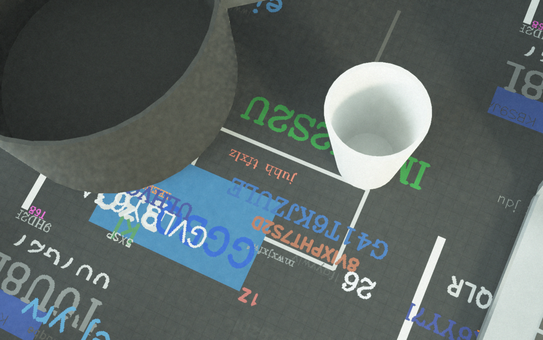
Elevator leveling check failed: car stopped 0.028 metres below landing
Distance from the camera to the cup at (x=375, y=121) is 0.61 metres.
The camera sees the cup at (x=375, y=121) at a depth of 0.61 metres.
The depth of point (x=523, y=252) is 0.578 metres.
